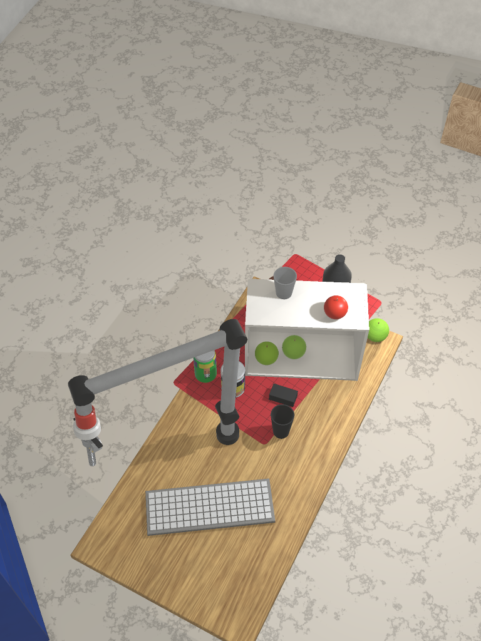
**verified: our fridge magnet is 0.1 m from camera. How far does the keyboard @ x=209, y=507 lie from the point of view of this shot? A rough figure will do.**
2.2 m

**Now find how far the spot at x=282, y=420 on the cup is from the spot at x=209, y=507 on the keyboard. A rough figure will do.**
0.3 m

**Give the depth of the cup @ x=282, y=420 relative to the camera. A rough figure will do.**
2.4 m

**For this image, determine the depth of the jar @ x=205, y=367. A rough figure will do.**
2.4 m

